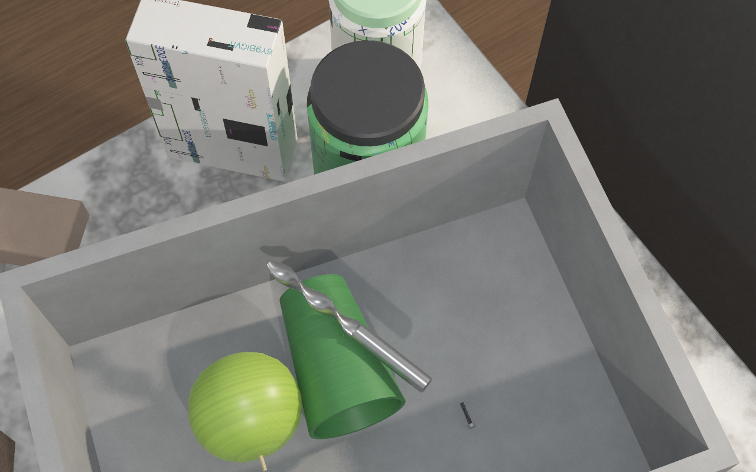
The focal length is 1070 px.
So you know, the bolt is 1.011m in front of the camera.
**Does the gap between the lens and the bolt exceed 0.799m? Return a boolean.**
true

